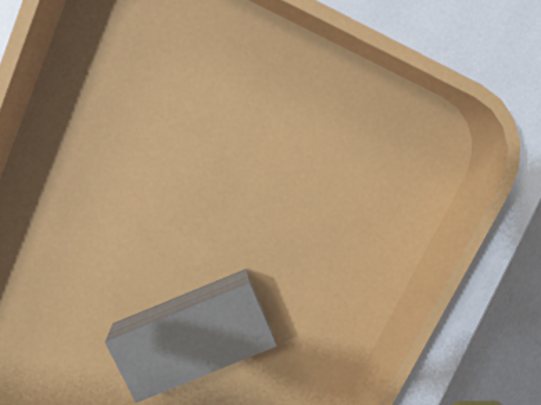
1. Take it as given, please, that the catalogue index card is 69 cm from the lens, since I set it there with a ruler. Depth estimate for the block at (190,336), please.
about 18 cm
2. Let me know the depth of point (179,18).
about 18 cm
